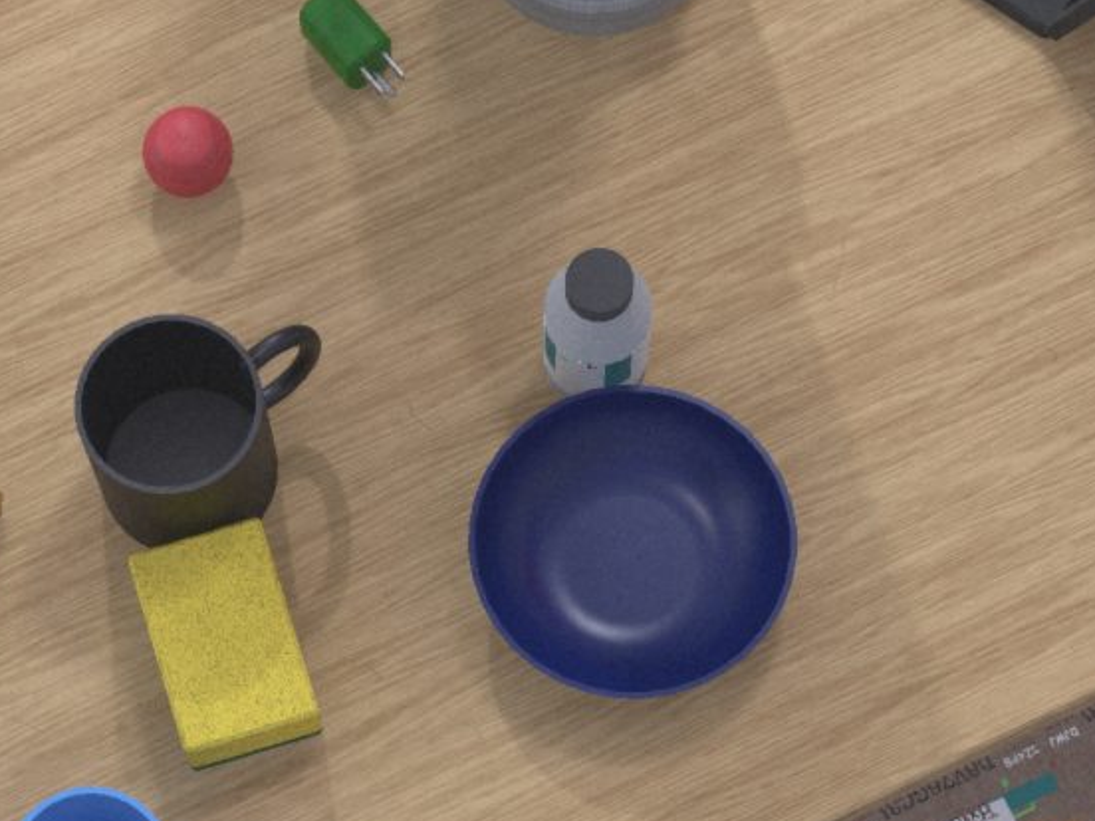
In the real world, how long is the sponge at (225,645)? 0.1 metres
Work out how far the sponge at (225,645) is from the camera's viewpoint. 1.6 metres
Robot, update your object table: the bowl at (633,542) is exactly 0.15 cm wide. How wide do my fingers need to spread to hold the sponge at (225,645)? 0.06 metres
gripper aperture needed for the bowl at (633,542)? That 0.15 cm doesn't fit this picture. I'd estimate 0.15 metres.
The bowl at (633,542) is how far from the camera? 1.64 metres
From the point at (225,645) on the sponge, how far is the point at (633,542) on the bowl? 0.2 metres
